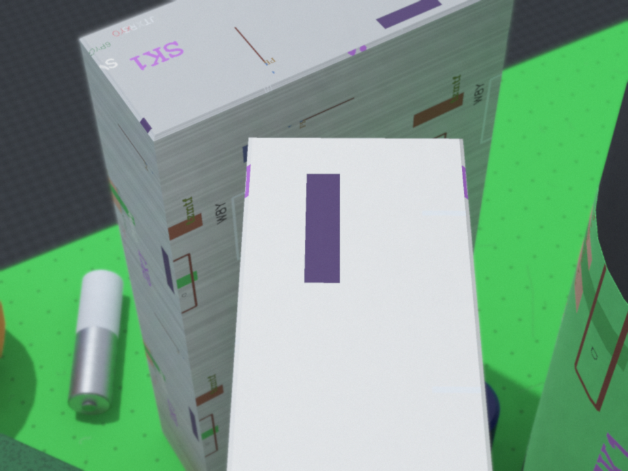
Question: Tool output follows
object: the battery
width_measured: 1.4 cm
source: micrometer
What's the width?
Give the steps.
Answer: True span = 1.4 cm (from the question)
No estimate is needed, so the answer is 1.4 cm.
